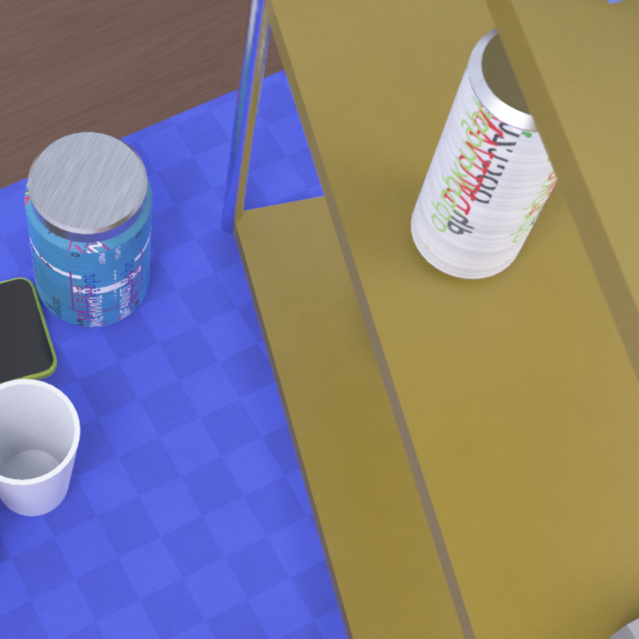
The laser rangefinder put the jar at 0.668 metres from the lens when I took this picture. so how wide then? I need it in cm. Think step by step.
Depth ~ 66.8 cm (as stated)
Edges: (28, 229), (150, 229)
Size in the image = 150 - 28 = 122 px
Focal length ~ 1400 px
True size = depth * size in the image / focal length = 66.8 * 122 / 1400 = 5.8 cm
